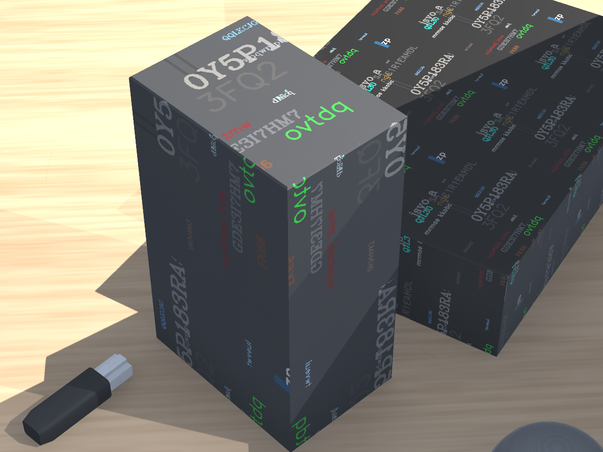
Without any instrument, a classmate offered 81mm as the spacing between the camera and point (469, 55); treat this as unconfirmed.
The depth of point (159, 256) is 643mm.
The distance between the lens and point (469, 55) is 767mm.
